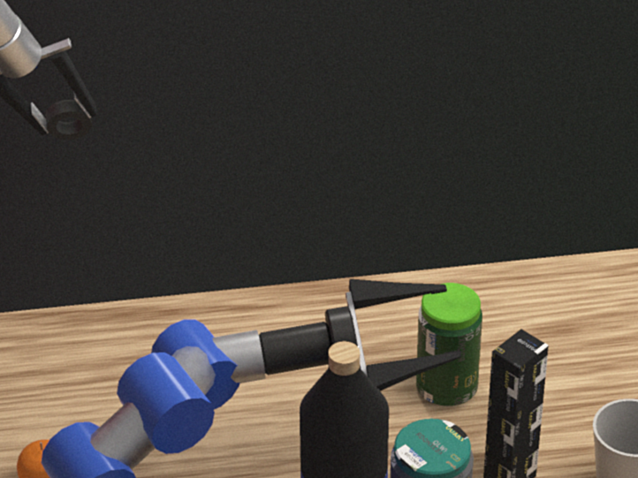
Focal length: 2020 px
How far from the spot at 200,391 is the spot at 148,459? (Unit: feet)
About 1 foot apart.
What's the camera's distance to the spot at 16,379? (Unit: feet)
Looks like 8 feet.
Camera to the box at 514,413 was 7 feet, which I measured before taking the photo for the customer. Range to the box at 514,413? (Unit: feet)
The camera is 7 feet from the box at 514,413.
